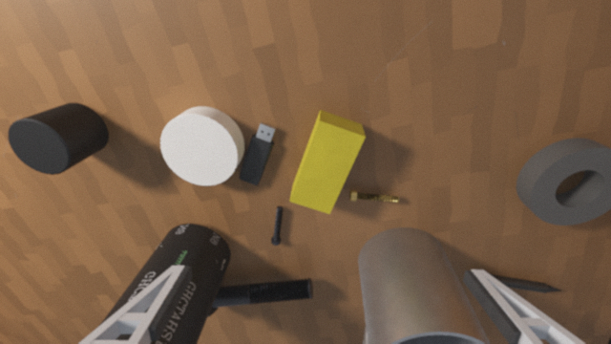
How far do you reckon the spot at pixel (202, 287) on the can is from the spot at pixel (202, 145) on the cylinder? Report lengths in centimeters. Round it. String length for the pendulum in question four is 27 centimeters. 11 centimeters
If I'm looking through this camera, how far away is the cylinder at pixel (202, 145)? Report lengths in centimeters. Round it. 22 centimeters
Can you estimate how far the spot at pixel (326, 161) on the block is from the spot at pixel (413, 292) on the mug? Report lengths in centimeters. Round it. 11 centimeters
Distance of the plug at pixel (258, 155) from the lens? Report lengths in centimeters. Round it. 23 centimeters
